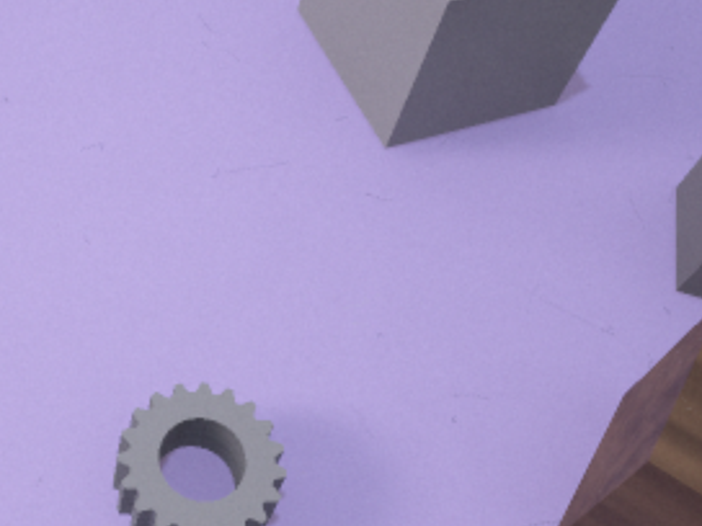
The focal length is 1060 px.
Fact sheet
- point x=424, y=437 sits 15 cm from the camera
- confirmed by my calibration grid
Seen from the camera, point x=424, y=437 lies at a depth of 15 cm.
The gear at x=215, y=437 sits 13.7 cm from the camera.
